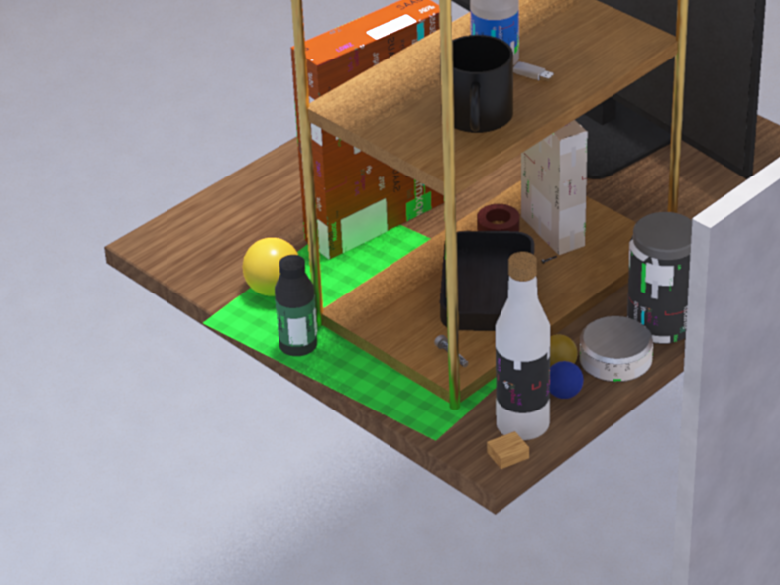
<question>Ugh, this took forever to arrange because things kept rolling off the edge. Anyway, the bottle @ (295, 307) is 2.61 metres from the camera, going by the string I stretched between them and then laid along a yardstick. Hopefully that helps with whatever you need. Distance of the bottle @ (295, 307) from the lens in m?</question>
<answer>The bottle @ (295, 307) is at a depth of 2.61 metres.</answer>
